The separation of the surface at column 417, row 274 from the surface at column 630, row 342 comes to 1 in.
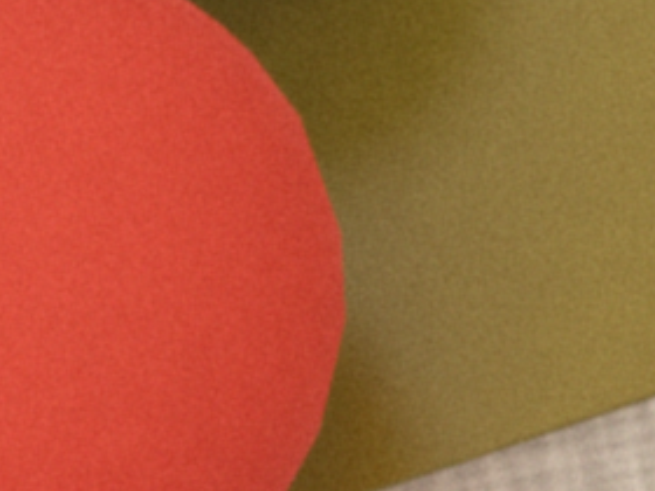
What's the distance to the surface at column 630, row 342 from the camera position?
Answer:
roughly 12 in
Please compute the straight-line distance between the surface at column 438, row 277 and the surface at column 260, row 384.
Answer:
roughly 2 in
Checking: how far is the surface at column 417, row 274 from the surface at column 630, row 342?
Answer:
1 in
